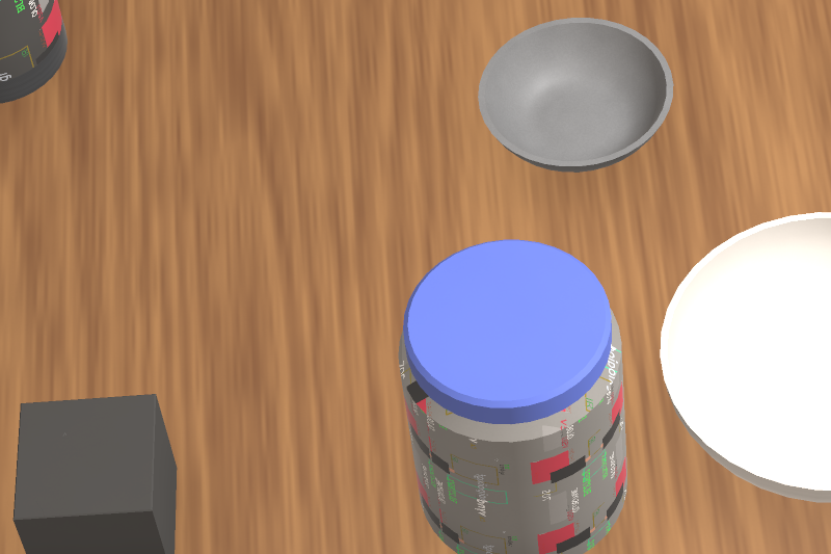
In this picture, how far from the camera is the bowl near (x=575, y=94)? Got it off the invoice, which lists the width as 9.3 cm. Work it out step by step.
Real size = 9.3 cm, as given
Edge pixels: (478, 95), (672, 95)
Size in the image = 672 - 478 = 194 px
Focal length ~ 2820 px
Depth = focal length * real size / size in the image = 2820 * 9.3 / 194 = 135.2 cm
